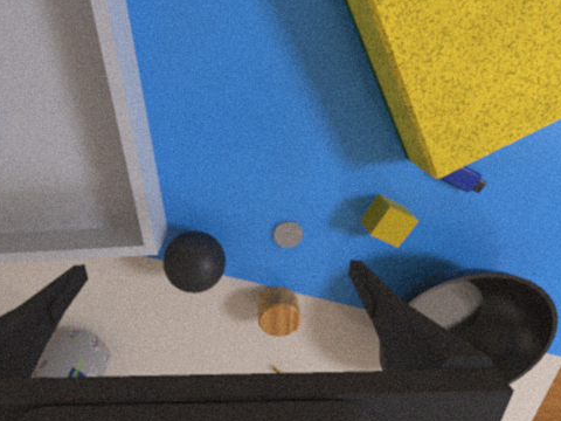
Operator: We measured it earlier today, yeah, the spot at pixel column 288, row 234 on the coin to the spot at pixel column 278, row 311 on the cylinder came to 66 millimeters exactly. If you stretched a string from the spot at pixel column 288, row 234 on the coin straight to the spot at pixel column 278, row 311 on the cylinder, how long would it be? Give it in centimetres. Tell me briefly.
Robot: 6.6 centimetres, going by the figure you gave.
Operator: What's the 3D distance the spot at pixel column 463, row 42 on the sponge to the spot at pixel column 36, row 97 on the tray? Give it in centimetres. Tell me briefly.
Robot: It comes to 26.7 centimetres.
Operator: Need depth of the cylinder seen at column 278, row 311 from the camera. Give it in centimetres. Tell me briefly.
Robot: 29.2 centimetres from the camera.
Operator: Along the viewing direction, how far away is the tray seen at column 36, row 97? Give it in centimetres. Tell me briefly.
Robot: 22.6 centimetres.
